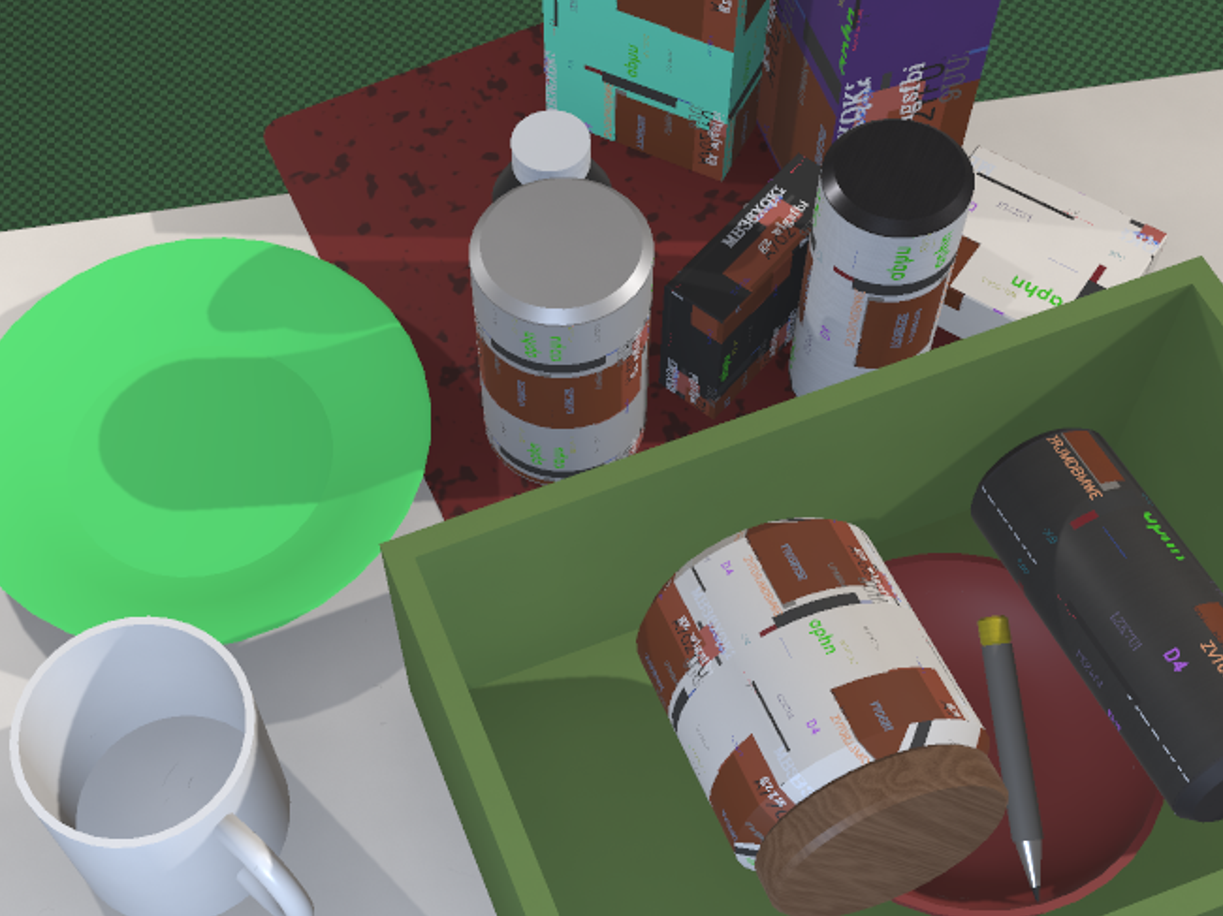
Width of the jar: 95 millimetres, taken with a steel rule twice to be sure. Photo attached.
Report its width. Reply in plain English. 95 millimetres wide.
